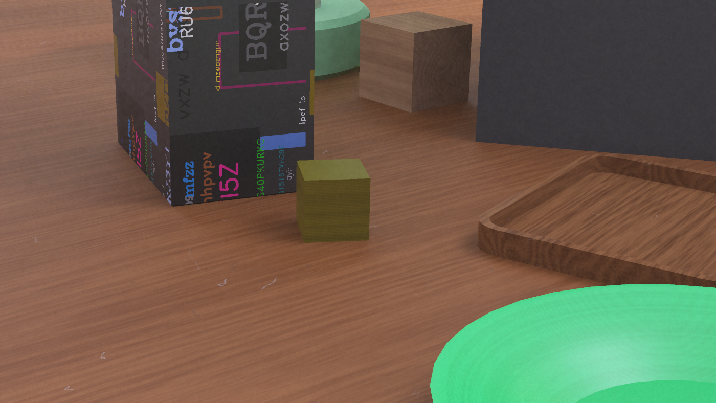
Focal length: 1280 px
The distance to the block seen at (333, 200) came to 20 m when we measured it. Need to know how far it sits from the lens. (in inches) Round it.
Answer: 20 m can't be right. It looks like about 20 inches.
